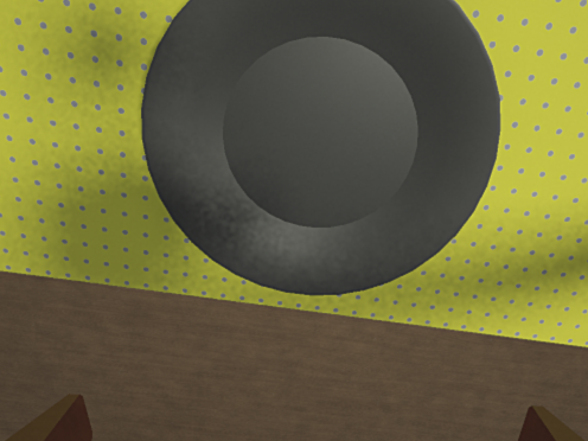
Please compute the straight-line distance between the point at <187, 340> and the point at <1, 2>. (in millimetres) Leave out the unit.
1281
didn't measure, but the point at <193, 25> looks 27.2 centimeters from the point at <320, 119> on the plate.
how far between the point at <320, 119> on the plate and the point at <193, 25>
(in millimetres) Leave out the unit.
104
